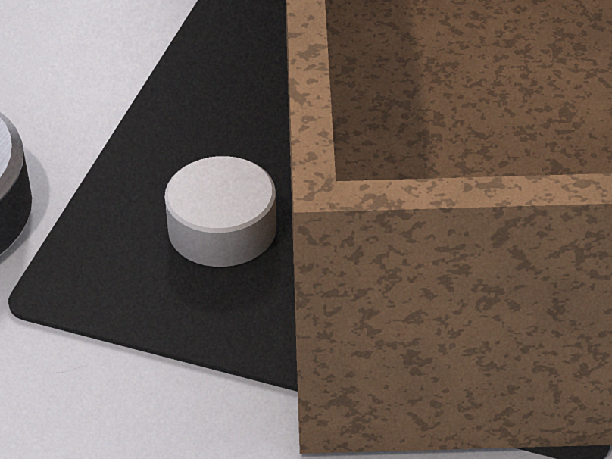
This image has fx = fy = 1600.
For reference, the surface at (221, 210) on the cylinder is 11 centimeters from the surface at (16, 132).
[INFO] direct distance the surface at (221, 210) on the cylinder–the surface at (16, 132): 11 centimeters.
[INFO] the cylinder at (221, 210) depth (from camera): 73.8 centimeters.
